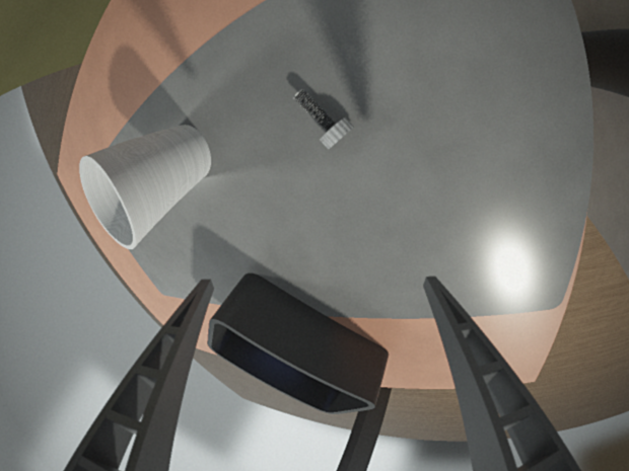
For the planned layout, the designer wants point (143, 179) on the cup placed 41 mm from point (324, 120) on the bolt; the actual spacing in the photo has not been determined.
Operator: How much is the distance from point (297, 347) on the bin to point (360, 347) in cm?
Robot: 6.8 centimetres
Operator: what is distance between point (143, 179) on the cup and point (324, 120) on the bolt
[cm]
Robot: 11 centimetres
